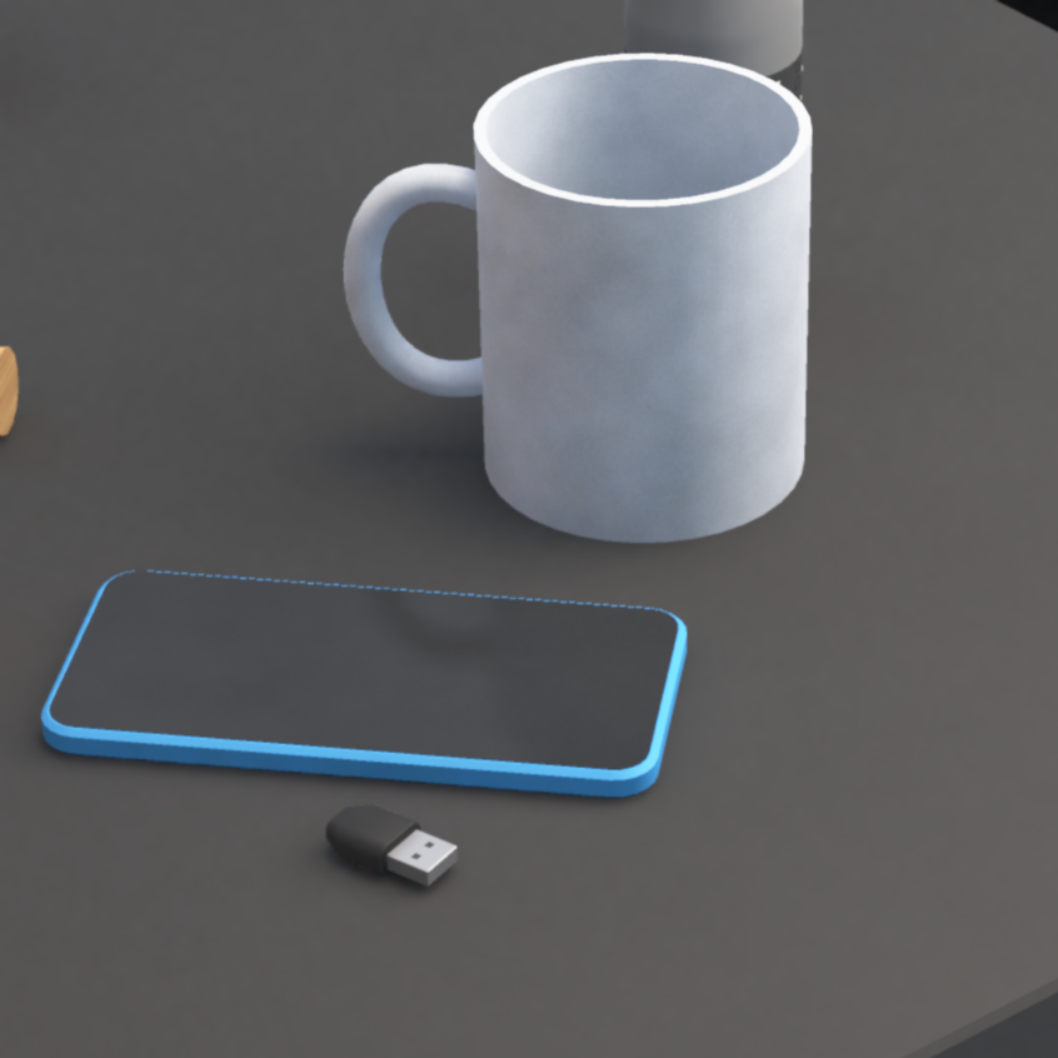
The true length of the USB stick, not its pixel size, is 31 mm.
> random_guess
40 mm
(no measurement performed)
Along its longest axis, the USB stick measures 31 mm.
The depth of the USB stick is 890 mm.
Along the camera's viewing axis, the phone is 946 mm out.
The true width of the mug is 125 mm.
